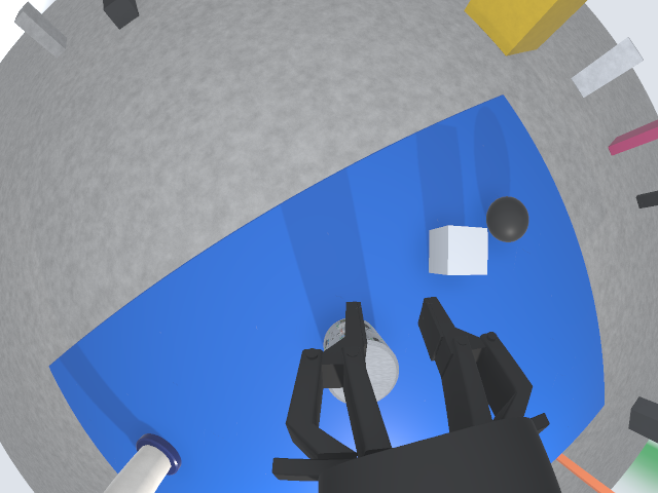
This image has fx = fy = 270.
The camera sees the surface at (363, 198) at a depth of 0.361 metres.
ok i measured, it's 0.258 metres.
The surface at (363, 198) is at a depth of 0.258 metres.
